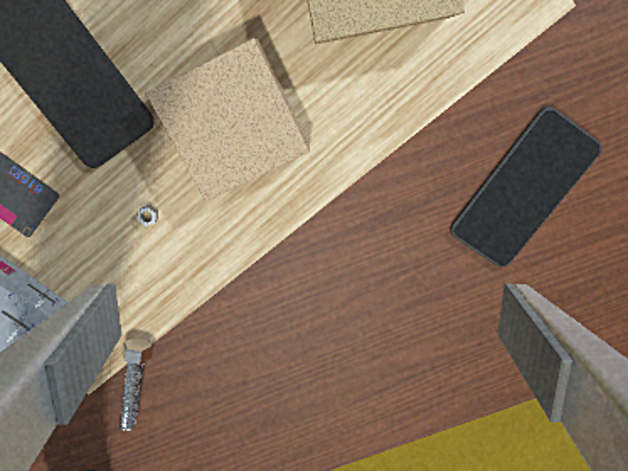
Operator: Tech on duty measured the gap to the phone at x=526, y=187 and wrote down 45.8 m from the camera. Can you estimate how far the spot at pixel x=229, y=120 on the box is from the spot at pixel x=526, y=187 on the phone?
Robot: Estimated: 26.7 cm.
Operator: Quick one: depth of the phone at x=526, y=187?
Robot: It looks closer to 45.8 cm, so I'd double-check that 45.8 m.
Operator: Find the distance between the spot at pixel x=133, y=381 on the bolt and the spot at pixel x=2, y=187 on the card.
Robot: approx 21.6 cm
